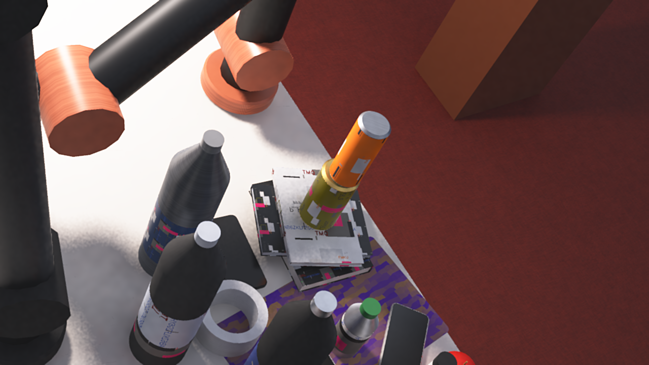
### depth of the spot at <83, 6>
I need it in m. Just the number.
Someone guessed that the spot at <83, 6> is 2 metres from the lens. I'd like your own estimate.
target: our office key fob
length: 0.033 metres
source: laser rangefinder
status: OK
1.8

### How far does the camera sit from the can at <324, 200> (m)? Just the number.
1.5

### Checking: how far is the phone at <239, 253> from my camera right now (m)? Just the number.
1.5

